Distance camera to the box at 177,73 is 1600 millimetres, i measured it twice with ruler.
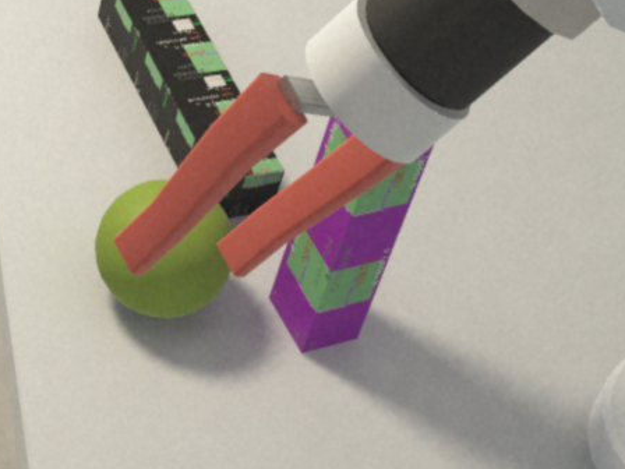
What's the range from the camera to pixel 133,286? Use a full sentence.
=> The depth of pixel 133,286 is 1442 millimetres.
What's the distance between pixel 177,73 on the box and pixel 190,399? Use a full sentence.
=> From pixel 177,73 on the box to pixel 190,399 it is 280 millimetres.
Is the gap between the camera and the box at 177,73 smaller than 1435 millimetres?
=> no
